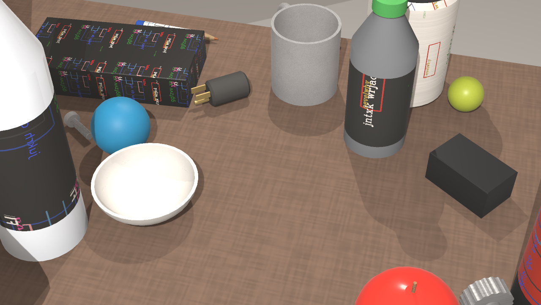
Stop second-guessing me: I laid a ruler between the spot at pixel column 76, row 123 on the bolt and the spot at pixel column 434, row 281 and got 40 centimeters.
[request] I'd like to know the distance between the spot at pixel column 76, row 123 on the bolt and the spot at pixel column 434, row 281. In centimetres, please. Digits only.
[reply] 40
